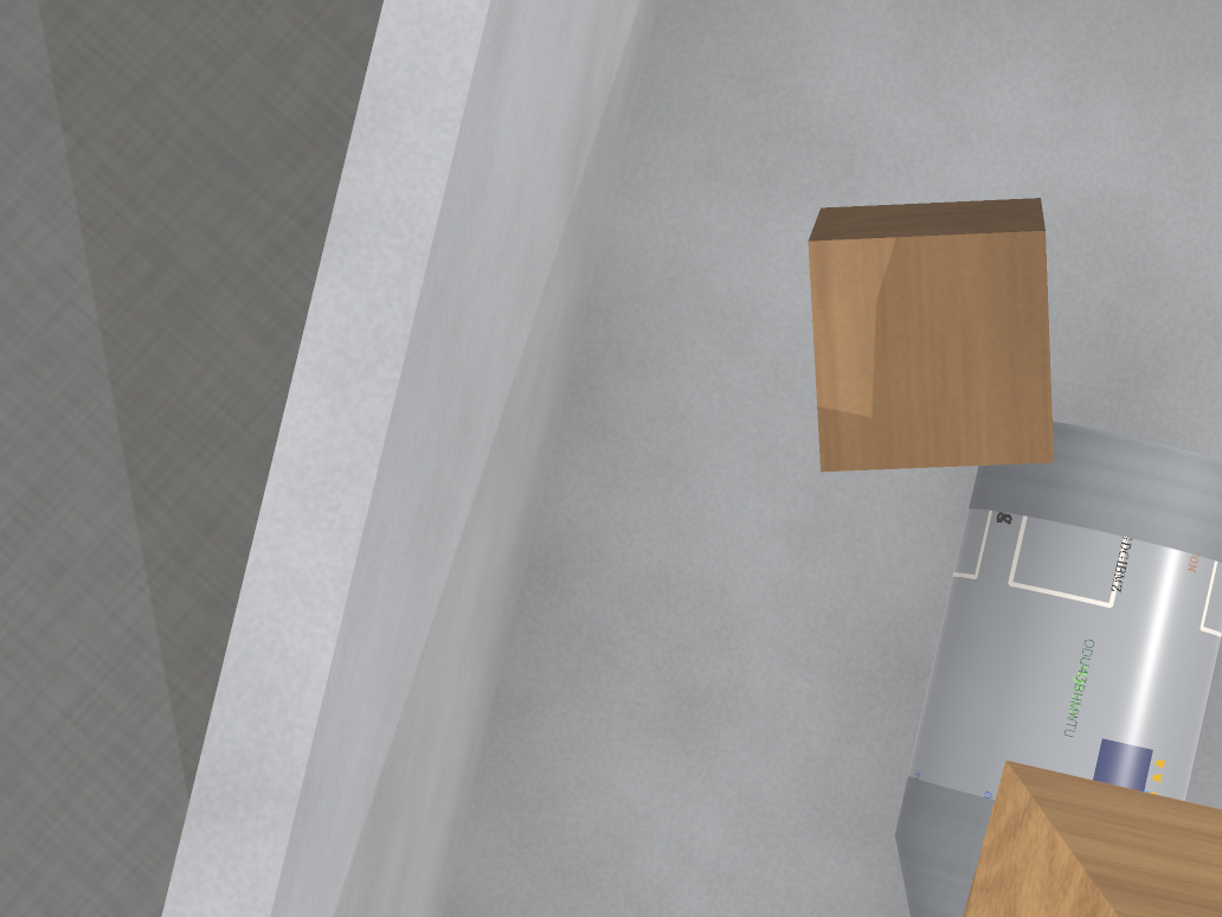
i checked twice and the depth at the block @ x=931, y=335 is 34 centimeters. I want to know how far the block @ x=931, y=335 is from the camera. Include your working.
Distance ≈ 34.0 cm (as stated)
There's nothing to calculate: the depth is 34.0 cm.
